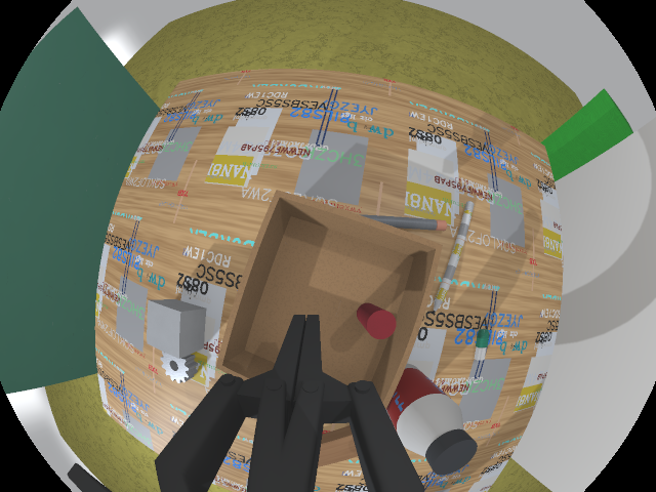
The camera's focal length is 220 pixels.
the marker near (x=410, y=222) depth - 210 mm.
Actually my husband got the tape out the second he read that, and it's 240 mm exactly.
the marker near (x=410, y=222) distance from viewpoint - 240 mm.
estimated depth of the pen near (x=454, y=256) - 234 mm.
